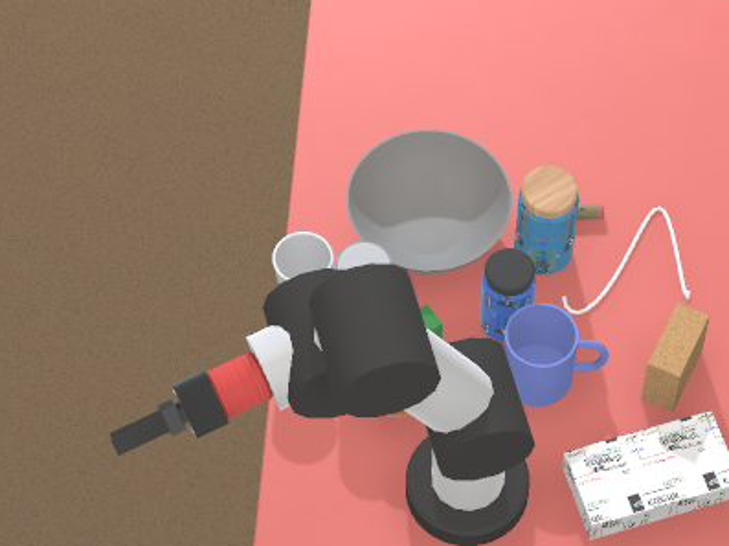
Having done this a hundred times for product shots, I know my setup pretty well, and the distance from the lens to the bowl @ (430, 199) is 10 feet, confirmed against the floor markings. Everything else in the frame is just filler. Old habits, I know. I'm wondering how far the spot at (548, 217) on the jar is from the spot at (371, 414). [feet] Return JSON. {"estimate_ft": 1.5}
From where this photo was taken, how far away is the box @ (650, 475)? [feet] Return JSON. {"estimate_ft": 9.3}
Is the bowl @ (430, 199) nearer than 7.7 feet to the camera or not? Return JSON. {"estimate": false}
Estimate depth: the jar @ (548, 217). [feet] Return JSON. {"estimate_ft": 9.5}
